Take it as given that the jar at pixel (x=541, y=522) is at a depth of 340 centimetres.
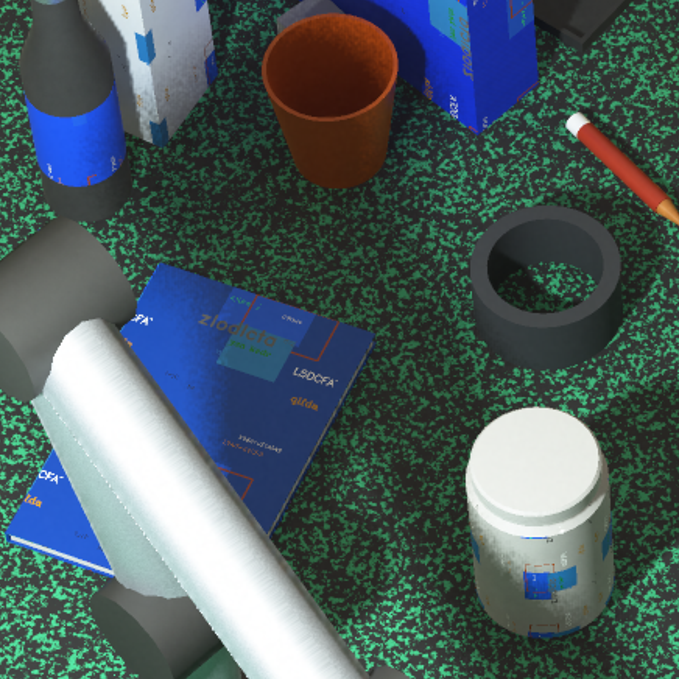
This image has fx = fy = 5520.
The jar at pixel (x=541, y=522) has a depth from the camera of 340 centimetres.
